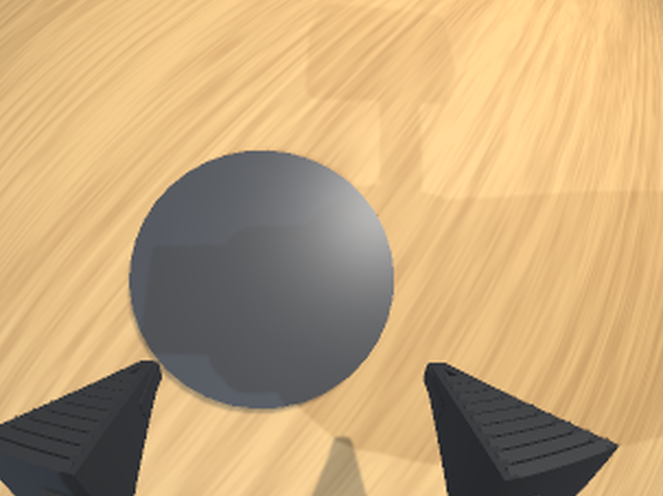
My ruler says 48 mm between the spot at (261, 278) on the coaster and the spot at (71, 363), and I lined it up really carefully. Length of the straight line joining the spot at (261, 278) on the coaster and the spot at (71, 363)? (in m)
0.048m
